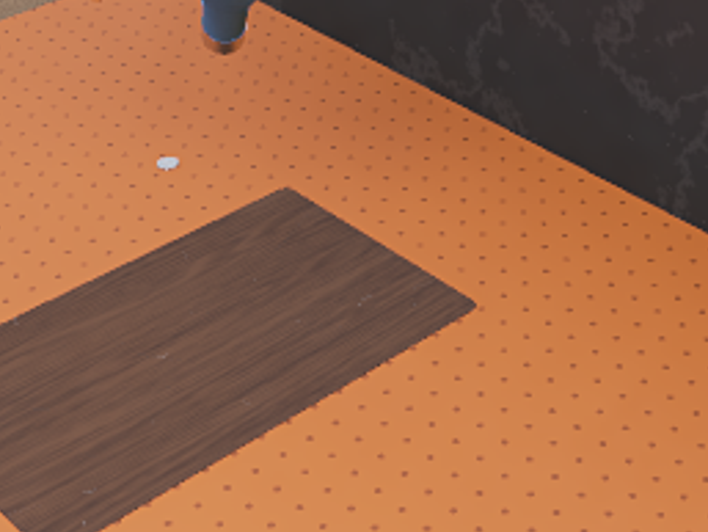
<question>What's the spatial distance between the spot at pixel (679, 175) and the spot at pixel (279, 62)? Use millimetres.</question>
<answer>378 millimeters</answer>
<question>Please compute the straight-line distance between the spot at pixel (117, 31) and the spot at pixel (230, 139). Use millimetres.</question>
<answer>237 millimeters</answer>
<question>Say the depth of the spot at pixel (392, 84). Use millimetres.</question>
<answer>1319 millimeters</answer>
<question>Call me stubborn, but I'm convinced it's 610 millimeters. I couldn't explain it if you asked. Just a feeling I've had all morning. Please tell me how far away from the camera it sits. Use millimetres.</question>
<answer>1319 millimeters</answer>
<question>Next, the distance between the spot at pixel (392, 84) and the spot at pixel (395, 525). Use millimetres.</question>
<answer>547 millimeters</answer>
